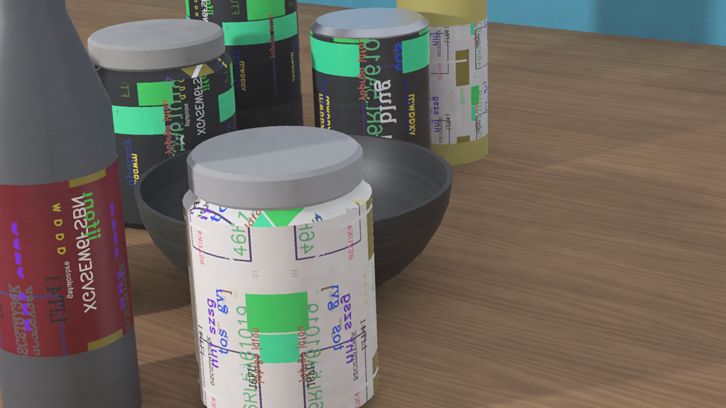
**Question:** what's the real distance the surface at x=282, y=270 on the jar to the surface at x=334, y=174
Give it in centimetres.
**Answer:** 4.4 centimetres

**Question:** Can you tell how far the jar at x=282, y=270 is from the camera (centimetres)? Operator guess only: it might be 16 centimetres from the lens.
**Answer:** 54.4 centimetres

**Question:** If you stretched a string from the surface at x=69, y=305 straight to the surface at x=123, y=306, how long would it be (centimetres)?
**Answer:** 2.8 centimetres

